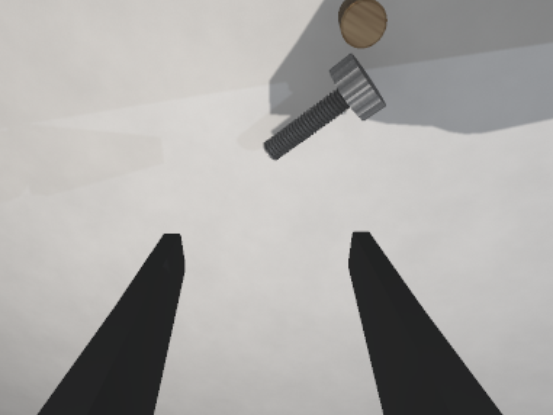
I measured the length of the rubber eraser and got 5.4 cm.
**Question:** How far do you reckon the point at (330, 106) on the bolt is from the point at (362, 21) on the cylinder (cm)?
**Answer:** 5.4 cm

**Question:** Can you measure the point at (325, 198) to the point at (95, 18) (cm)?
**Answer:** 20.7 cm

